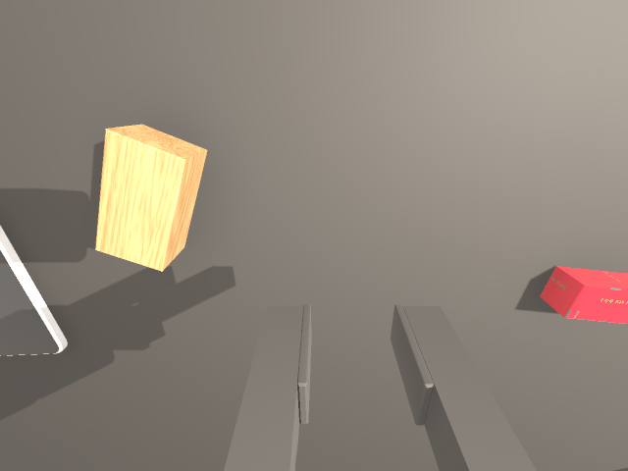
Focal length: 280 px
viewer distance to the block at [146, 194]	15 cm
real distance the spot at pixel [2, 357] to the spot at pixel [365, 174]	36 cm
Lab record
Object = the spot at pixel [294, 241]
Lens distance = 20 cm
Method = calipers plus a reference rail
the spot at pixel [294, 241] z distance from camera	20 cm
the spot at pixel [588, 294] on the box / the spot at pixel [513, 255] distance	5 cm
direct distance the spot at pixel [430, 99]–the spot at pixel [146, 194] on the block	17 cm
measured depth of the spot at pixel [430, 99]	16 cm
